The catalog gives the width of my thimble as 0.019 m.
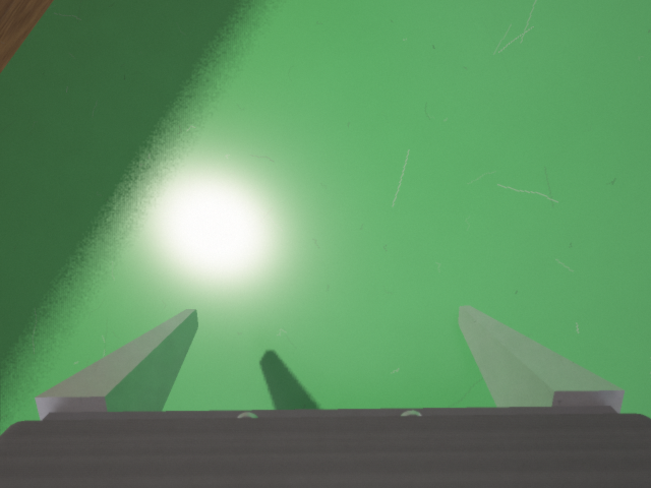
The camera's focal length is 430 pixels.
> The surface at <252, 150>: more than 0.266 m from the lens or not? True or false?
false
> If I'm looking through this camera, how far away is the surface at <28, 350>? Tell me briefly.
Looks like 0.211 m.
